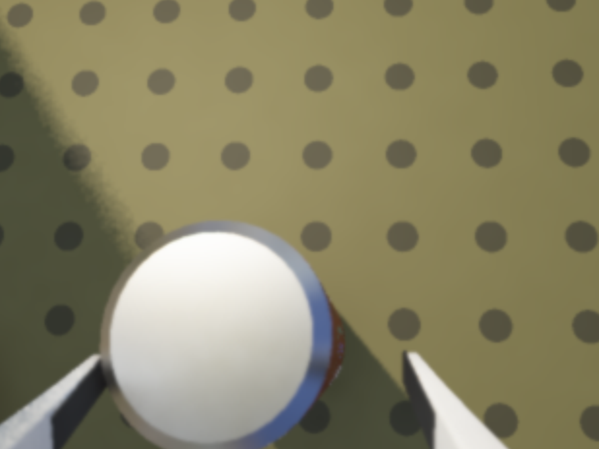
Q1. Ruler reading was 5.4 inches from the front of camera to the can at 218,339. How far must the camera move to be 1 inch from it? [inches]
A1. 4.4 inches.

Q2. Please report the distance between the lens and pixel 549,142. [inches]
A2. Approx. 11 inches.

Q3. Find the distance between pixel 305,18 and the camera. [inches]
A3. Approx. 12 inches.

